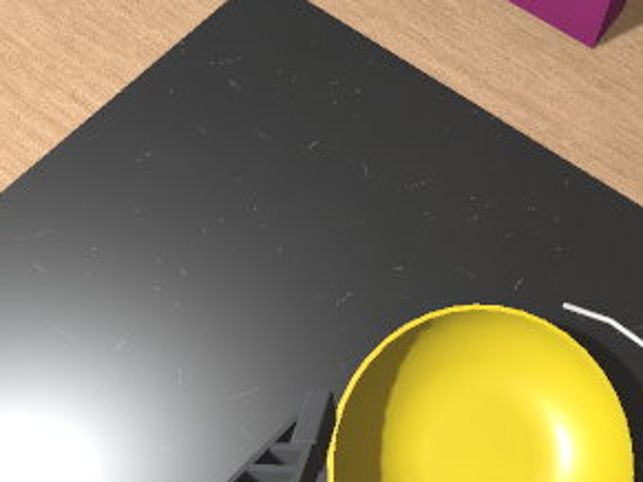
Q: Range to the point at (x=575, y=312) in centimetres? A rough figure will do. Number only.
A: 35
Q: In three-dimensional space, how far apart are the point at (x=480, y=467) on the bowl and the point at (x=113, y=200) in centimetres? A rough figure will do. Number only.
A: 29
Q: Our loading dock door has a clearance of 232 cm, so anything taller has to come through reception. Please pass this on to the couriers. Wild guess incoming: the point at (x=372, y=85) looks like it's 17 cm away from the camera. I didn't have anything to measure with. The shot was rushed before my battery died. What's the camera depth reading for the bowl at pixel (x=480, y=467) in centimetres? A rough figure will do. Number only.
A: 32
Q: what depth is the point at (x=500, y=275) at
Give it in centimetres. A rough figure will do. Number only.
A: 37
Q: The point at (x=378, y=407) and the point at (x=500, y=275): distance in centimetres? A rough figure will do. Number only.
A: 11
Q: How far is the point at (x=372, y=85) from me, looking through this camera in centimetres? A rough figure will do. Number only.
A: 44
